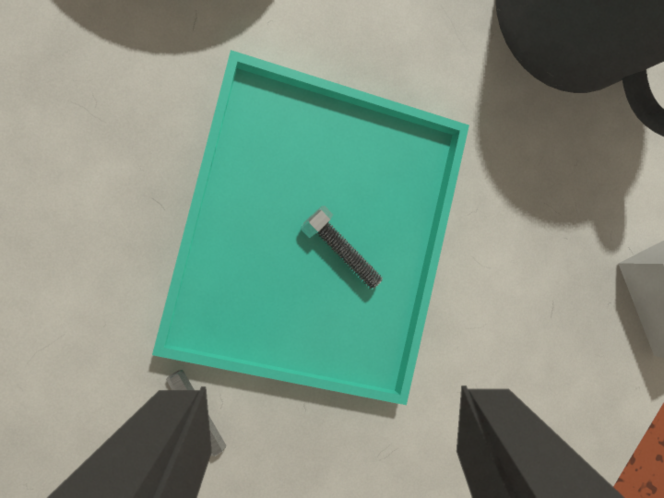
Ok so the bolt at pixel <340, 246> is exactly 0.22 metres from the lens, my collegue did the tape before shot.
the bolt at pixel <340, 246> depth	0.22 metres
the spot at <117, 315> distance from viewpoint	0.213 metres
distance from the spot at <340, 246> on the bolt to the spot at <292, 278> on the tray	0.025 metres
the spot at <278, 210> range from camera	0.224 metres
